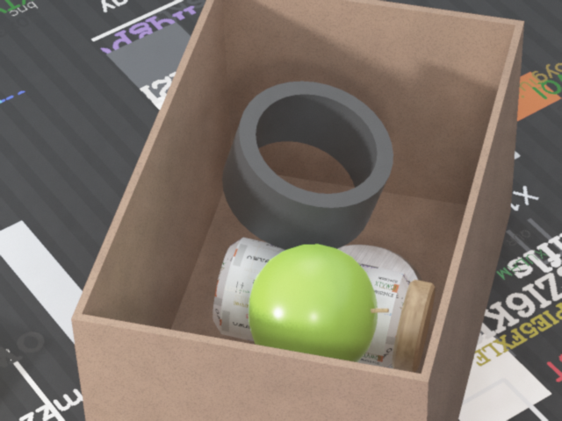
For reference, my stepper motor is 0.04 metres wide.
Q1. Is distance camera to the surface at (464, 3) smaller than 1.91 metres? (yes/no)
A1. yes

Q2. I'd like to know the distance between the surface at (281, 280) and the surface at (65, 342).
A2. I'd say 0.23 metres.

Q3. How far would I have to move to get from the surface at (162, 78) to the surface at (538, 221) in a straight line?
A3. Close to 0.3 metres.

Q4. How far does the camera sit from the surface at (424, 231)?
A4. The depth is 1.45 metres.

